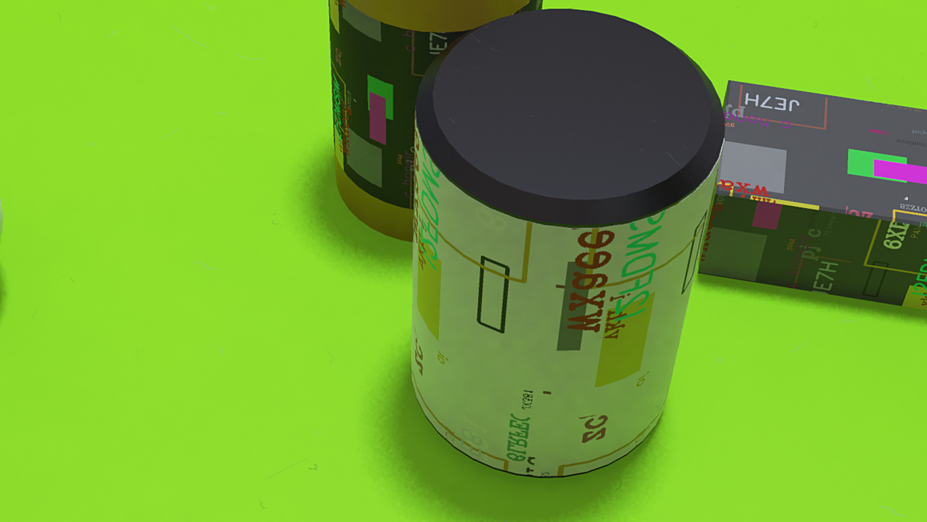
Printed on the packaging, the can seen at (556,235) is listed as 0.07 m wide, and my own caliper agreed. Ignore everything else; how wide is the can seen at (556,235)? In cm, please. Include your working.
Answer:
Physical size ≈ 7.0 cm (from the question)
No estimate is needed, so the answer is 7.0 cm.
